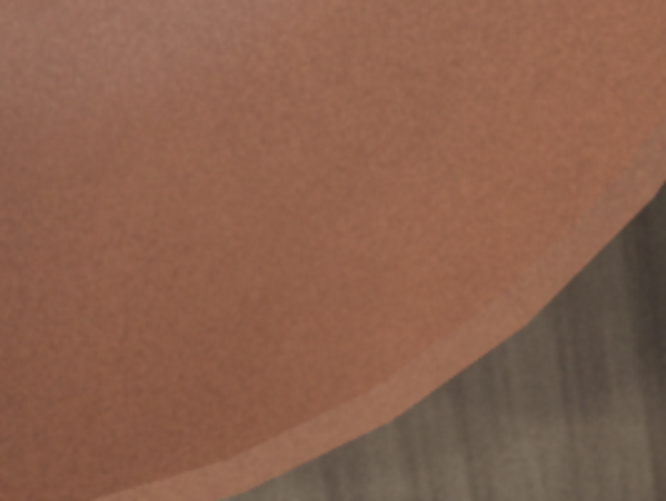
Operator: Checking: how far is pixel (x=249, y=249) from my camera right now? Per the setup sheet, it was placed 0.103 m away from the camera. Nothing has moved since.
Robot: 0.103 m.
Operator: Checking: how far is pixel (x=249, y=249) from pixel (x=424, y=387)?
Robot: Around 0.023 m.
